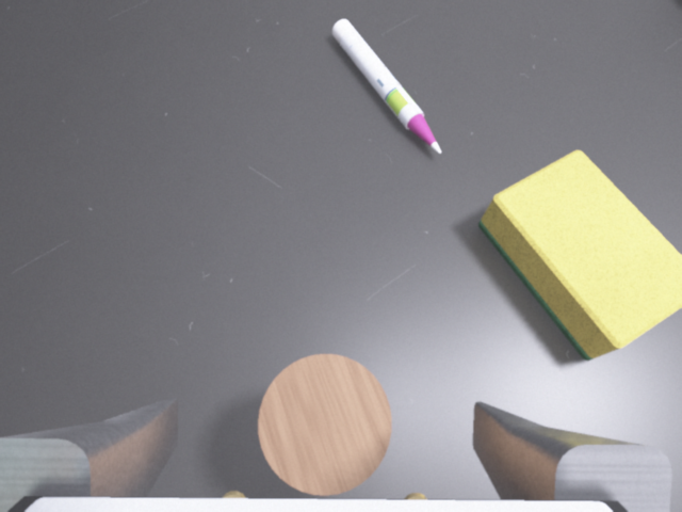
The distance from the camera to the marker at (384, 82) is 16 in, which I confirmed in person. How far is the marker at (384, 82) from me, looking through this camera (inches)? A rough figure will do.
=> 16 in
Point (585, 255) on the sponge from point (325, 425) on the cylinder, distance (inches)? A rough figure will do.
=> Approx. 8 in
